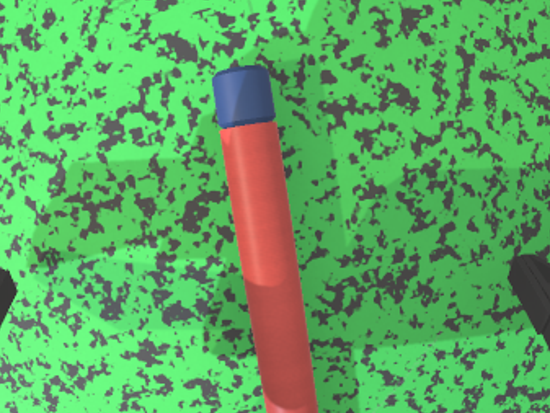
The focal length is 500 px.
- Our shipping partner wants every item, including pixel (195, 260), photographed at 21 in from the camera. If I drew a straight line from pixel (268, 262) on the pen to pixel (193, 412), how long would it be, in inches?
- 1.7 in
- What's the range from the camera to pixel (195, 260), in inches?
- 3.9 in
